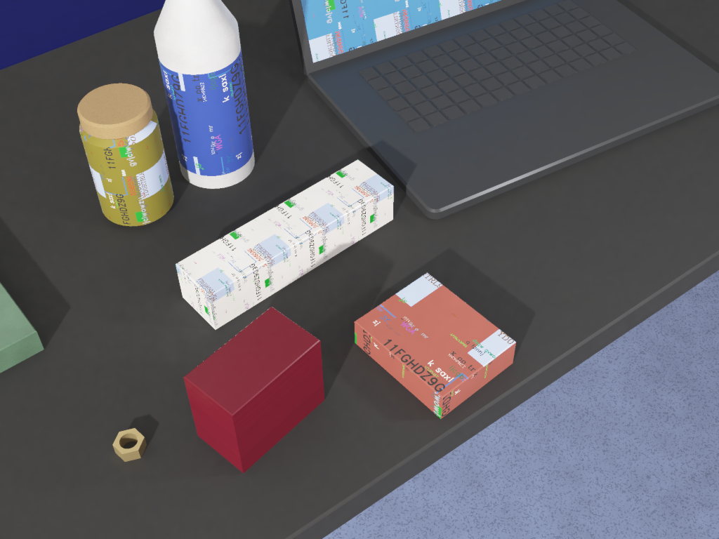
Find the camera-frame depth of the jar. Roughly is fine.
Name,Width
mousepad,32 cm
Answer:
78 cm.
